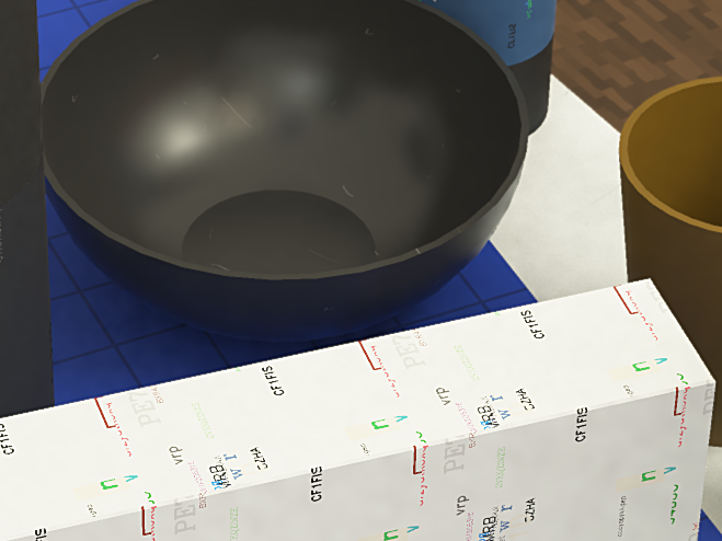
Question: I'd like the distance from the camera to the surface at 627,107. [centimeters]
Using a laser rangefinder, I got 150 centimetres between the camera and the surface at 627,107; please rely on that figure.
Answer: 150 centimetres

